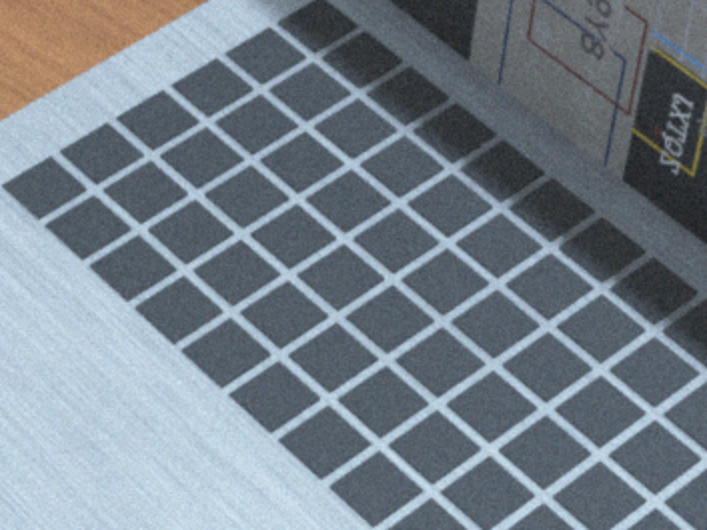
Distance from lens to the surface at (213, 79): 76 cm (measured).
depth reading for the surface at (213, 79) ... 76 cm
